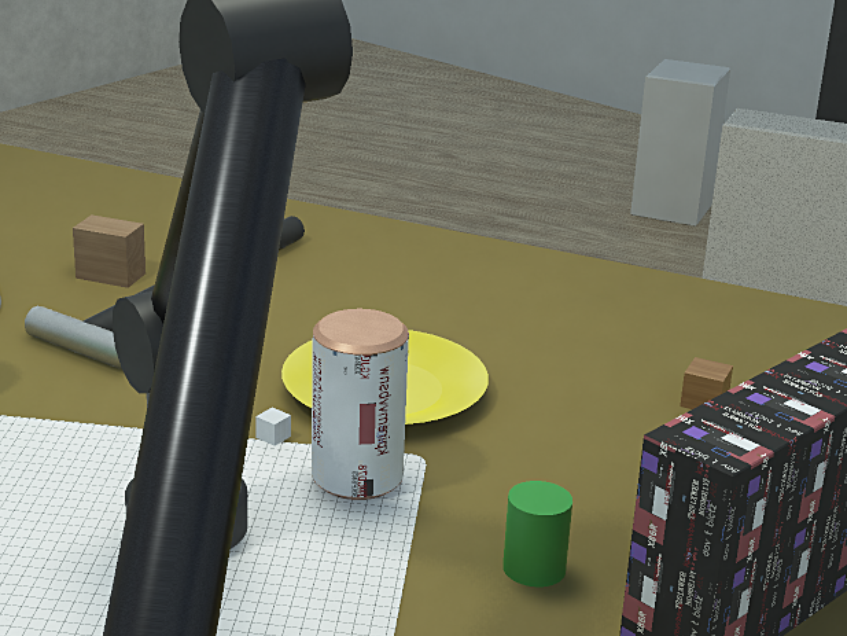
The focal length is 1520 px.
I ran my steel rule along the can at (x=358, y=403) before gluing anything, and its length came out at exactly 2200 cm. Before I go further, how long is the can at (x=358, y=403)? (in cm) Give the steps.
2200 cm can't be right, so I'll go by the picture.
Depth ~ 106.0 cm
Edge pixels: (355, 499), (361, 310)
Size in the image = sqrt((361 - 355)**2 + (499 - 310)**2) = 189 px
Real size = depth * size in the image / focal length = 106.0 * 189 / 1520 = 13.2 cm
